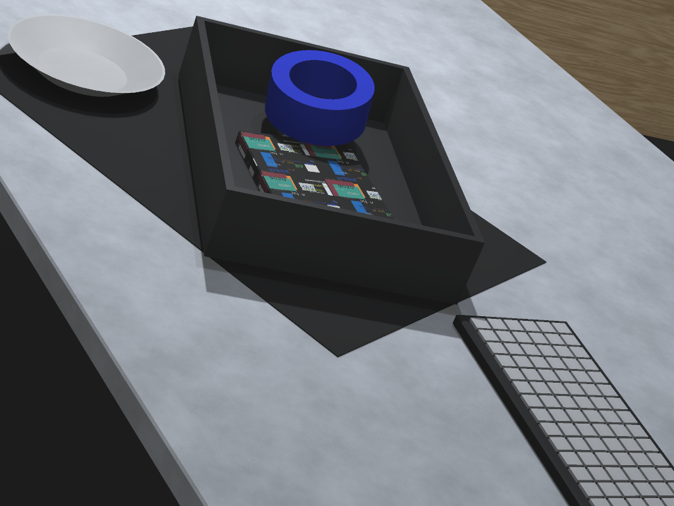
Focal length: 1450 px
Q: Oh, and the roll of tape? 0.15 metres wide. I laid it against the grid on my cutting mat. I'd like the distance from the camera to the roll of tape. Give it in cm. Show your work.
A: Real size: about 15.0 cm (given)
Edge pixels: (268, 86), (369, 110)
Apparent size = sqrt((369 - 268)^2 + (110 - 86)^2) = 104 px
Distance = focal length * real size / apparent size = 1450 * 15.0 / 104 = 209.1 cm
